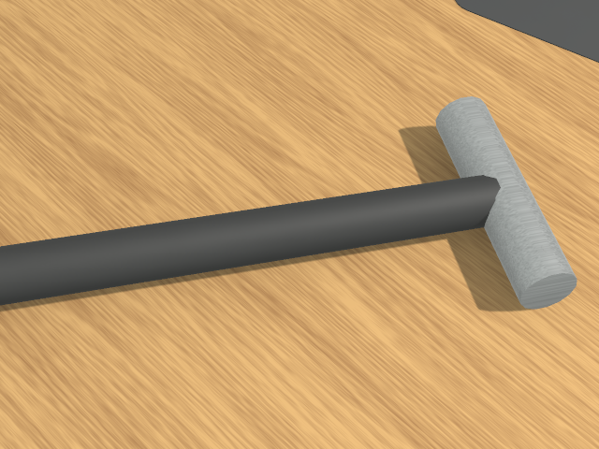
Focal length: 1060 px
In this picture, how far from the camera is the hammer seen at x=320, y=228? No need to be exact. Approximately 47 centimeters
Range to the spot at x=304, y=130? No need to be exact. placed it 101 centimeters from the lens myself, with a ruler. 101 centimeters
